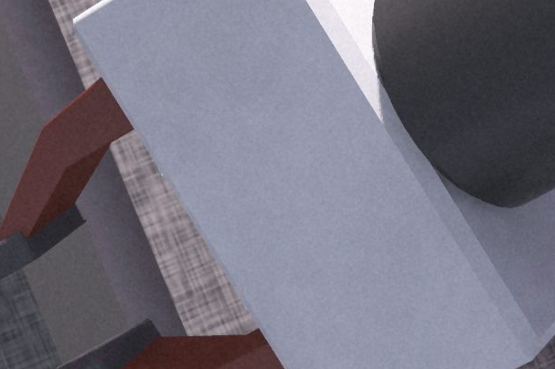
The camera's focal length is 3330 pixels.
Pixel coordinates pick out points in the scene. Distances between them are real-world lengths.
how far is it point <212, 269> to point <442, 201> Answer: Roughly 105.7 centimetres.
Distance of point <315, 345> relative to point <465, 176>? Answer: Roughly 5.3 centimetres.
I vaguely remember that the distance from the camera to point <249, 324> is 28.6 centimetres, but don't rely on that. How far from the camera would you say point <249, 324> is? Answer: Roughly 173.4 centimetres.
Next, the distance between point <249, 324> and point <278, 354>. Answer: Roughly 102.4 centimetres.
